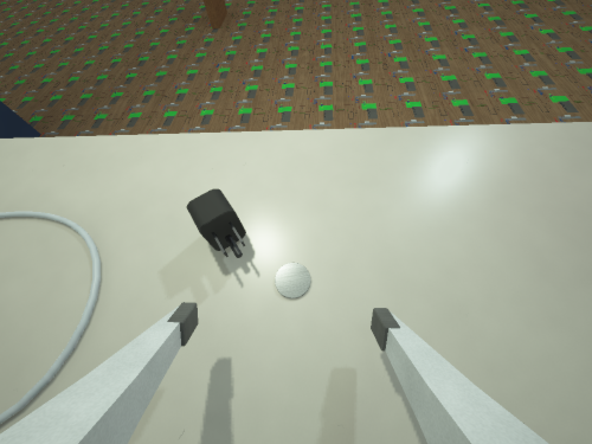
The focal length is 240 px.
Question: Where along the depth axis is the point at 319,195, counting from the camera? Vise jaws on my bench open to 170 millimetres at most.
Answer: 198 millimetres

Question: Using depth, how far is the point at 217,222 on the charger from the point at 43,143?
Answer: 275 millimetres

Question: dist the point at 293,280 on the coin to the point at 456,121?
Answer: 1611 millimetres

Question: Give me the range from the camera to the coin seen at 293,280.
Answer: 161 millimetres

